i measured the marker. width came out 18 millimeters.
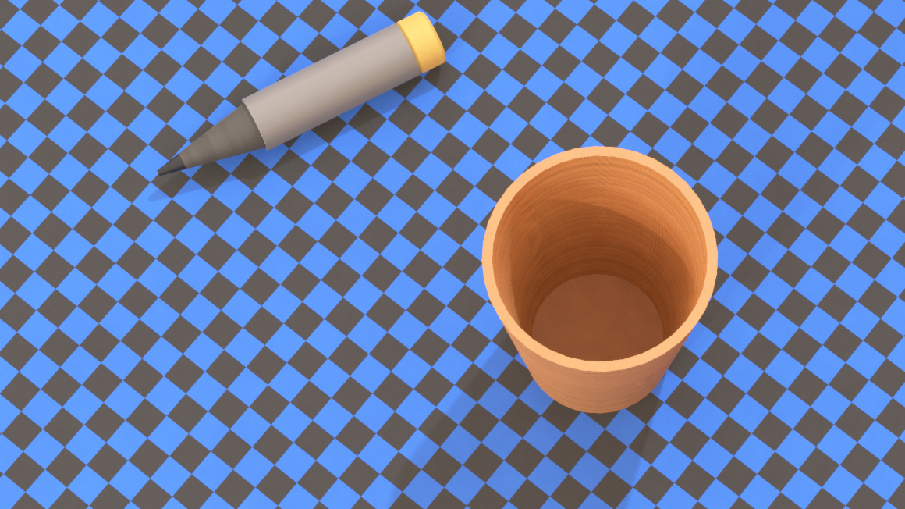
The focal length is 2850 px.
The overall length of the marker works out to 98 millimeters.
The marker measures 18 millimeters across.
